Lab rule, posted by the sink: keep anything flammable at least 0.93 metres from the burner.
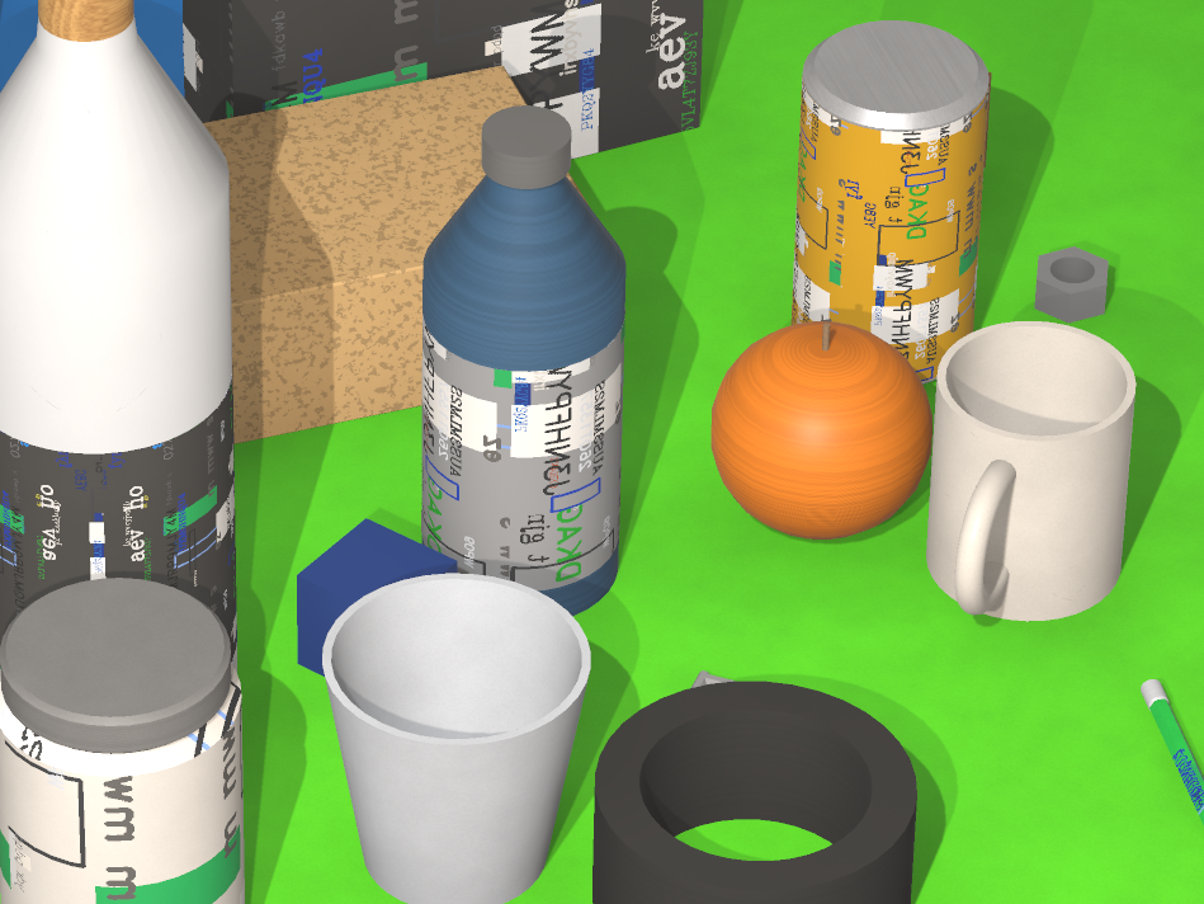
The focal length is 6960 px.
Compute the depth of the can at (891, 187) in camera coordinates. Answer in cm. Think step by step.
Real size ≈ 6.5 cm
Endpoints: (797, 195), (979, 206)
Size in the image = √((979 − 797)² + (206 − 195)²) = 182 px
Distance from the camera = focal length × real size / size in the image = 6960 × 6.5 / 182 = 248.6 cm
